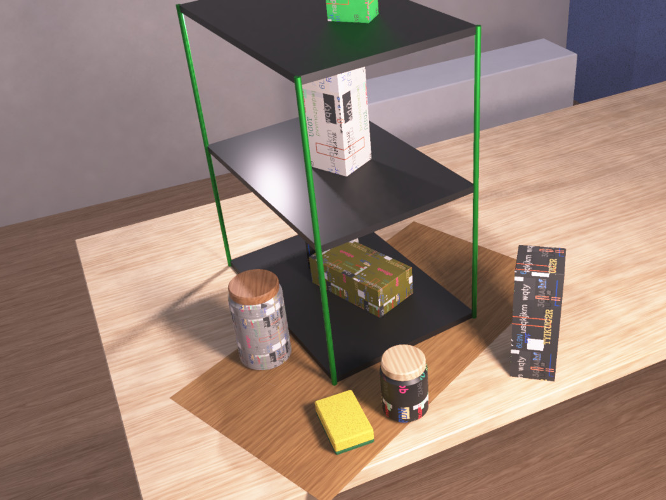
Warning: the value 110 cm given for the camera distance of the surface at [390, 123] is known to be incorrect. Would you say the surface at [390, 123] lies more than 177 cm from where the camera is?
yep
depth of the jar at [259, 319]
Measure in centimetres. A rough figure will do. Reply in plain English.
The jar at [259, 319] is at a depth of 119 cm.
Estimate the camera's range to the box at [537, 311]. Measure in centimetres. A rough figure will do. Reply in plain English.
The z-distance from the camera to the box at [537, 311] is 110 cm.
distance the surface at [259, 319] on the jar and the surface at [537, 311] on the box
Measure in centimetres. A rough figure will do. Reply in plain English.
The straight-line distance between the surface at [259, 319] on the jar and the surface at [537, 311] on the box is 41 cm.
